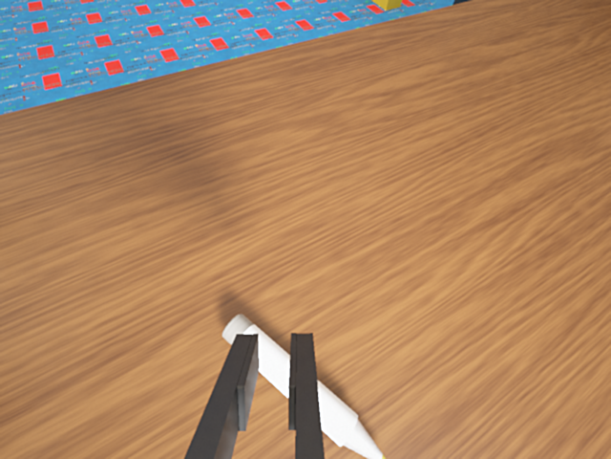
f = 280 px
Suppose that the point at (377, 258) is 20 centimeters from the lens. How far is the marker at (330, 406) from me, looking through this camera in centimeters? 13.9 centimeters
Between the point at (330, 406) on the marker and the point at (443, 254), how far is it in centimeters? 13.1 centimeters
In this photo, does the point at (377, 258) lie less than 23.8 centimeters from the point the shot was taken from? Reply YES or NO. YES
